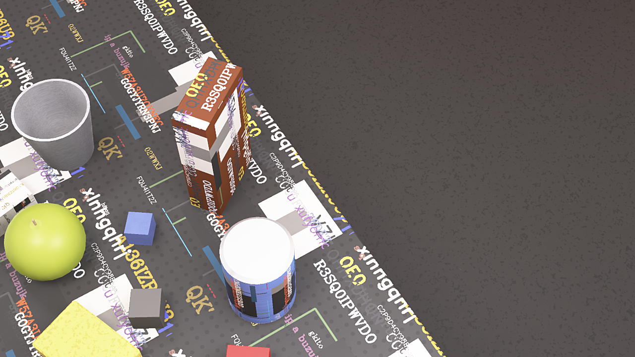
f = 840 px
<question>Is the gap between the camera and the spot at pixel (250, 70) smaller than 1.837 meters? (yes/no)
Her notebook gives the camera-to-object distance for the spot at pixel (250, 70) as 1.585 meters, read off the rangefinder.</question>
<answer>yes</answer>
